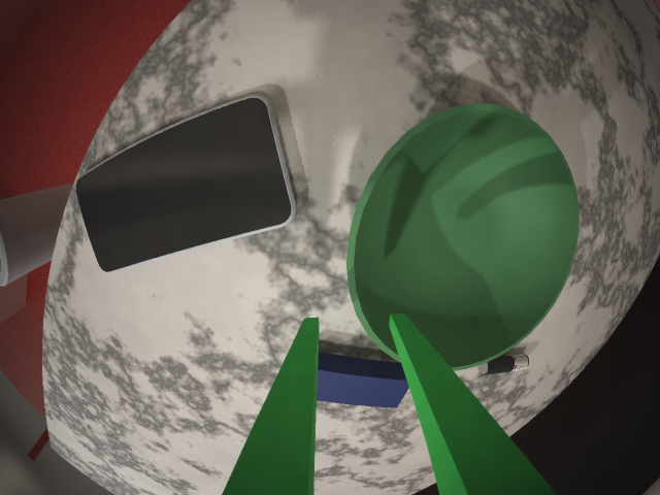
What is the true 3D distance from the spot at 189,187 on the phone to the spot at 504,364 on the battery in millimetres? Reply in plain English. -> I get 256 mm.
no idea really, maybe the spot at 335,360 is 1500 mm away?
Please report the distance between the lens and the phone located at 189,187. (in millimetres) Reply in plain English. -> Roughly 130 mm.
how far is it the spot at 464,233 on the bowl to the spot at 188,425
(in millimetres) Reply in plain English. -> roughly 290 mm
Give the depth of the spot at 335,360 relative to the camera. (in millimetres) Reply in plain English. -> 169 mm from the camera.
